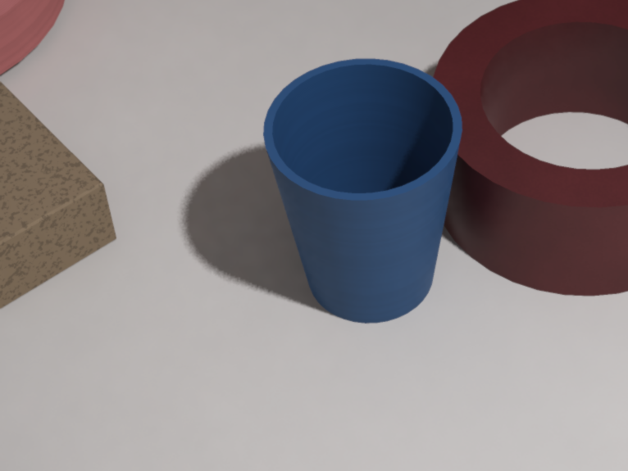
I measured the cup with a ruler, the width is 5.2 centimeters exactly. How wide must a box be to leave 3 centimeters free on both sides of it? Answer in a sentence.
That comes to 11.2 centimeters.
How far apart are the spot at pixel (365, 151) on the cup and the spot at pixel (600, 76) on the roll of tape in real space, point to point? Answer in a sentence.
The straight-line distance between the spot at pixel (365, 151) on the cup and the spot at pixel (600, 76) on the roll of tape is 9.2 centimeters.
